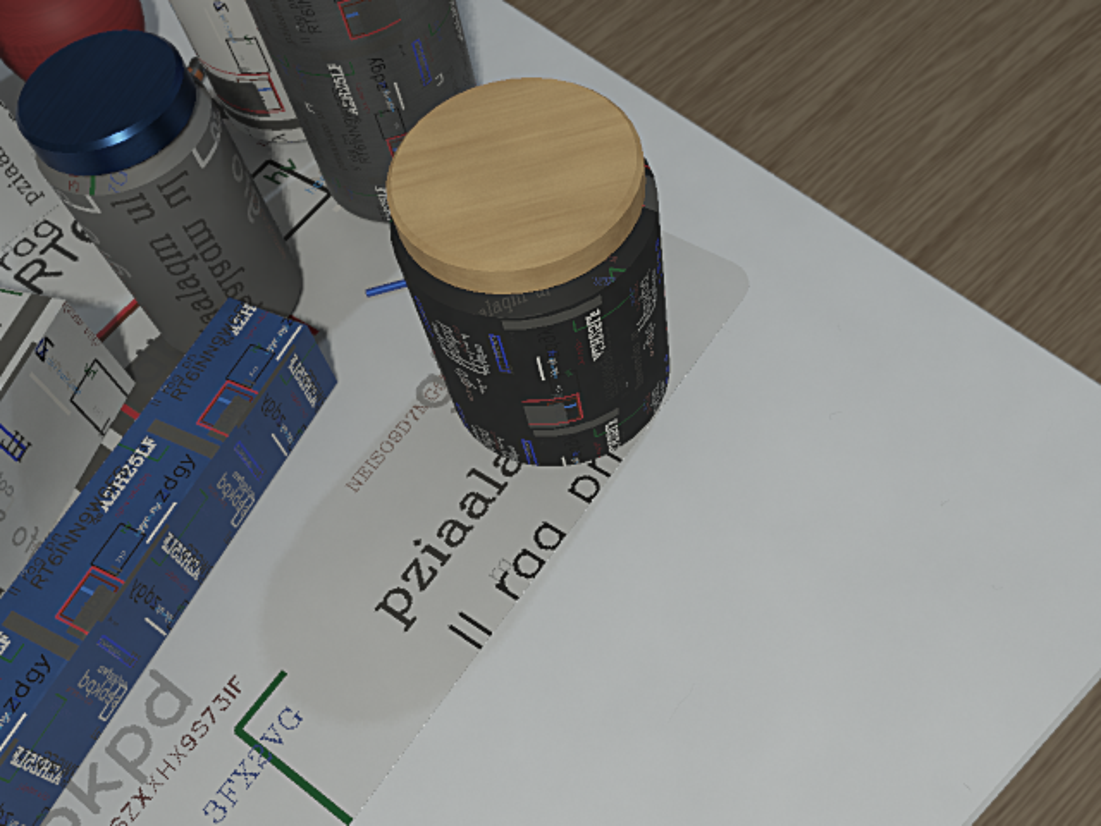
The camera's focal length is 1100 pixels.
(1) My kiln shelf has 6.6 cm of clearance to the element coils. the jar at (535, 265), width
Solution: Roughly 8.3 cm.
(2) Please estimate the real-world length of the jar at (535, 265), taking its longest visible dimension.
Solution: Roughly 14 cm.
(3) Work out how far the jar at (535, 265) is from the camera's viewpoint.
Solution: Roughly 32.3 cm.
